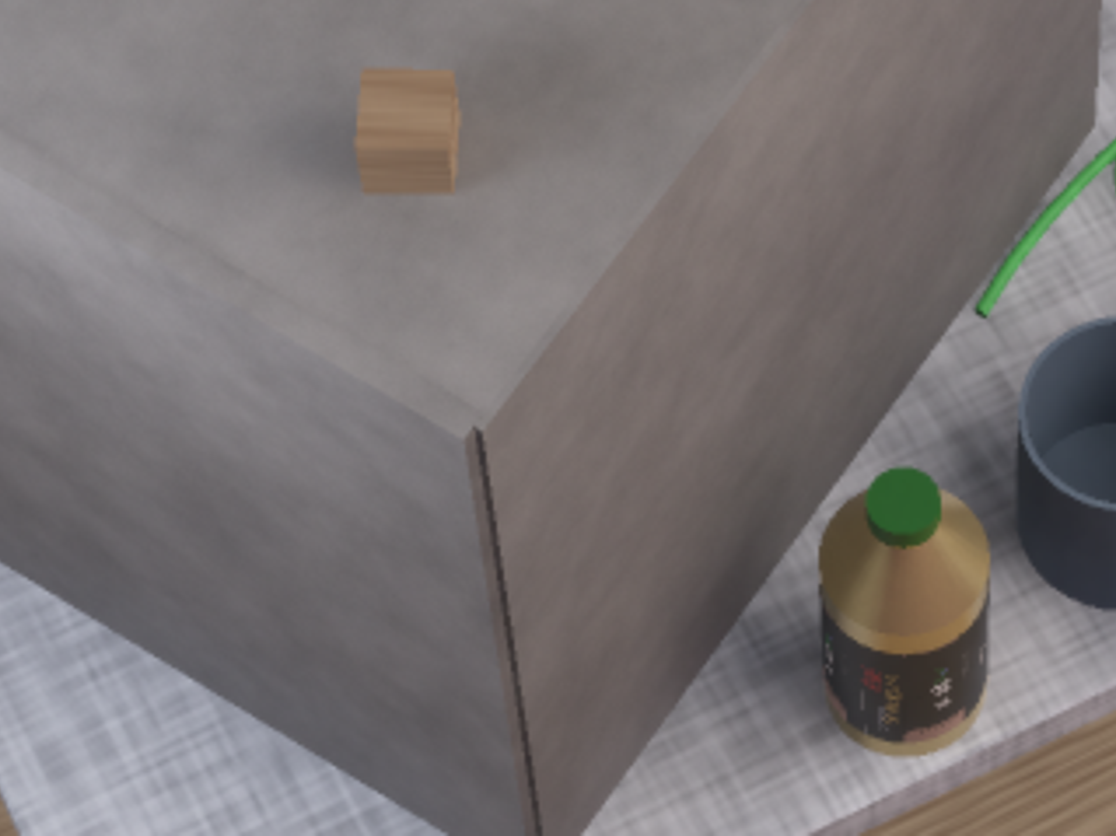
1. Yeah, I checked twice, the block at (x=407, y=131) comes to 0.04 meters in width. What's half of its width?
Going by the figure you gave, it's 0.02 meters.
